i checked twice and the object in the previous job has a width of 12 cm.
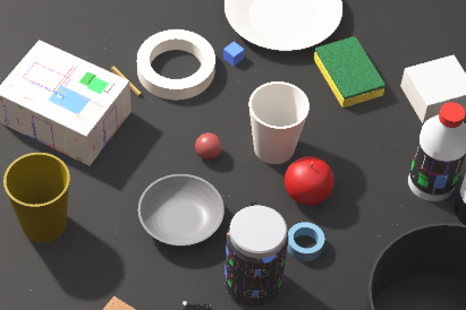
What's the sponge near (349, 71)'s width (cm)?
7
